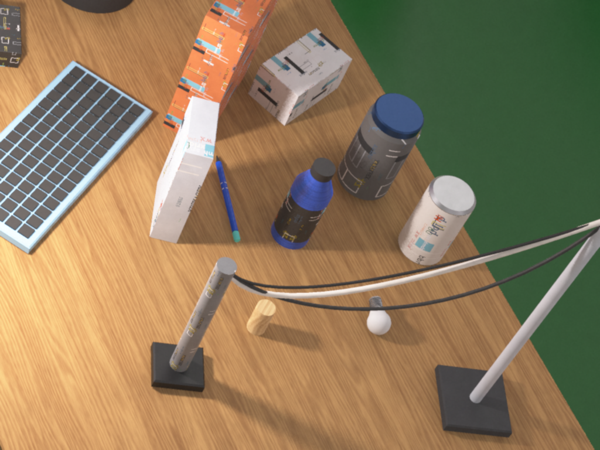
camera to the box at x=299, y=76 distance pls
I'd say 2.28 m.
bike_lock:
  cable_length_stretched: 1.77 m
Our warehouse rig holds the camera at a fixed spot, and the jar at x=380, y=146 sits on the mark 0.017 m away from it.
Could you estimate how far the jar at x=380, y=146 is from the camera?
That 0.017 m doesn't fit this picture. I'd estimate 2.18 m.
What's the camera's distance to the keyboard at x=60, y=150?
Close to 2.13 m.
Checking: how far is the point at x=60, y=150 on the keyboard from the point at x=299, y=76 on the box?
0.36 m
